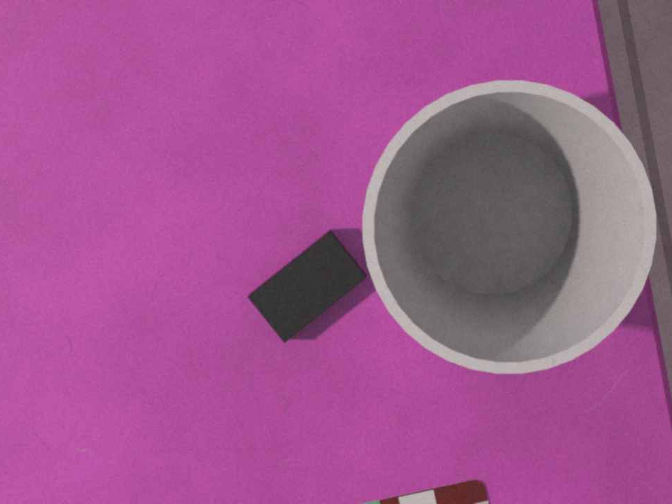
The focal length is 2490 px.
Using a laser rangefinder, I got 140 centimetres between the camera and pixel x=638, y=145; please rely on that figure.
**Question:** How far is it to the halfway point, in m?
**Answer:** 0.7

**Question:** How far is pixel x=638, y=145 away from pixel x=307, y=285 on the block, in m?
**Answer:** 0.689

